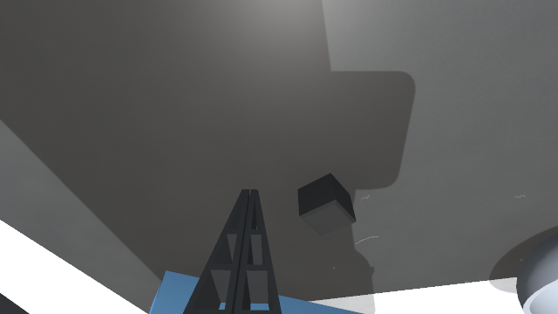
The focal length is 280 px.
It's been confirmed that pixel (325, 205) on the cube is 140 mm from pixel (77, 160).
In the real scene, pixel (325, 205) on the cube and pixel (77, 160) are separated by 140 mm, point to point.
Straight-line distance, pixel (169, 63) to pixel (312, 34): 61 mm.
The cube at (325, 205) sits 144 mm from the camera.
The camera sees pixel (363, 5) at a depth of 103 mm.
